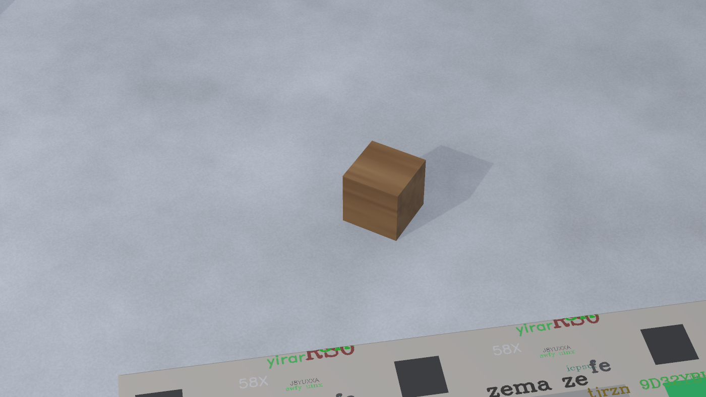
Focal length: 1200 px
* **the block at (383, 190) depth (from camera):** 422 millimetres
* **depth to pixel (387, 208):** 426 millimetres
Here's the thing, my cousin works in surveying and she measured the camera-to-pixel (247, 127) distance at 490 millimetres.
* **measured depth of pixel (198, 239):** 444 millimetres
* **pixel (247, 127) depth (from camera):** 490 millimetres
